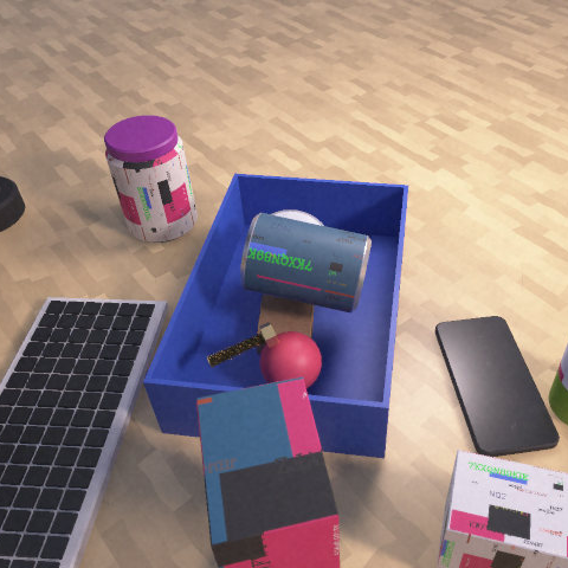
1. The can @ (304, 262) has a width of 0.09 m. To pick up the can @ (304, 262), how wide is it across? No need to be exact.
0.09 m.
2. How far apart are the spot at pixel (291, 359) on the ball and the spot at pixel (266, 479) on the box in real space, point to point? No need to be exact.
0.27 m.
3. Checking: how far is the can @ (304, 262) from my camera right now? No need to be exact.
0.7 m.
